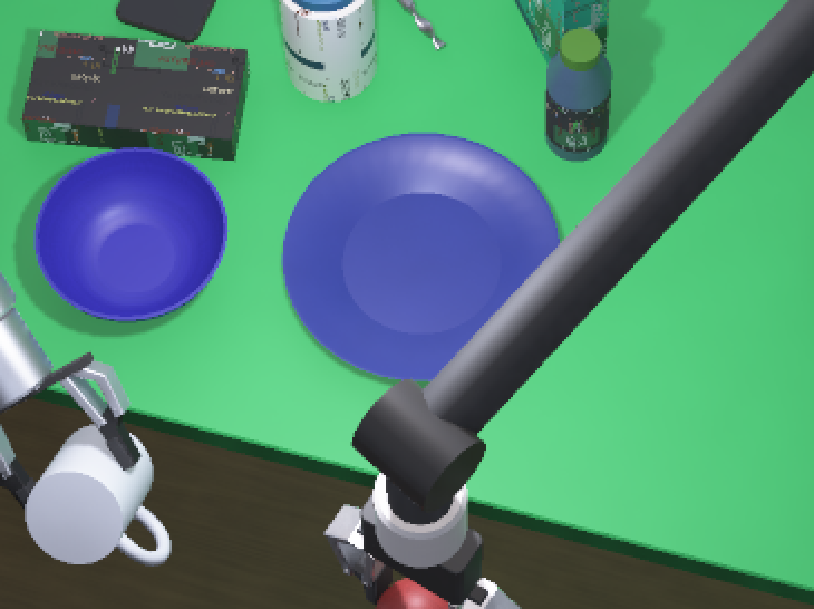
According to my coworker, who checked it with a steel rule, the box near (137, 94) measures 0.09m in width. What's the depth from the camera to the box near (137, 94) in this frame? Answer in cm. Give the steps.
Actual span = 9.0 cm (your figure)
Opposite edges: (131, 146), (141, 42)
Span in pixels = sqrt((141 - 131)^2 + (146 - 42)^2) = 104 px
Focal length ≈ 3060 px
Distance from the camera = focal length * actual span / span in pixels = 3060 * 9.0 / 104 = 264.8 cm
